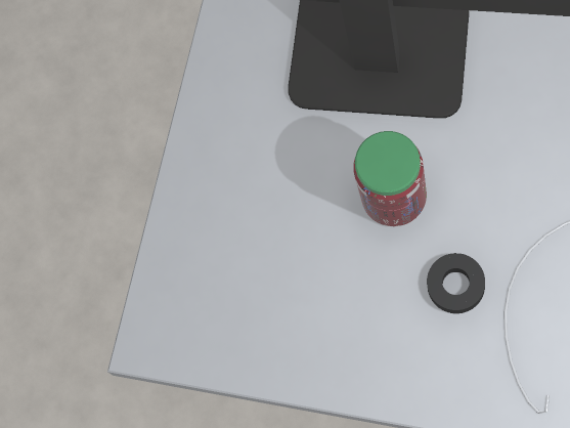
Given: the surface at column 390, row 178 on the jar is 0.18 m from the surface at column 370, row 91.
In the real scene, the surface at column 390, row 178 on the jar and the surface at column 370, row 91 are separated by 0.18 m, point to point.
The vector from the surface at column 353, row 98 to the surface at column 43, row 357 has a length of 0.96 m.
